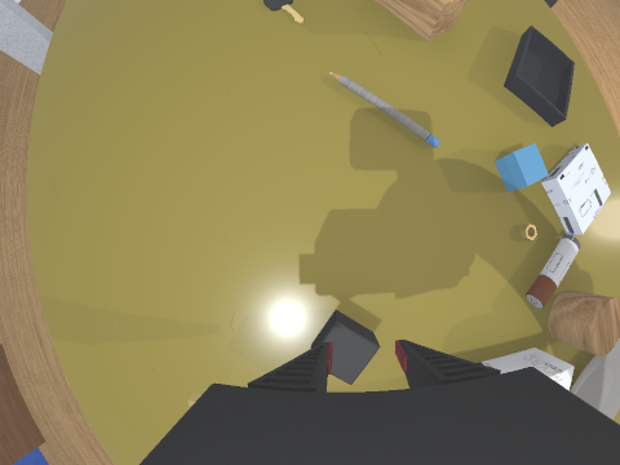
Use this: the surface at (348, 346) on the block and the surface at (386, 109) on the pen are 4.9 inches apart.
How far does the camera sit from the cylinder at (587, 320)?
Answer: 3.7 inches
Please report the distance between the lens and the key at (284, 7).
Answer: 5.9 inches
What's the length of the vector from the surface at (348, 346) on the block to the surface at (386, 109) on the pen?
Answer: 4.9 inches
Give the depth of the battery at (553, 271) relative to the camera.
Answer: 4.7 inches
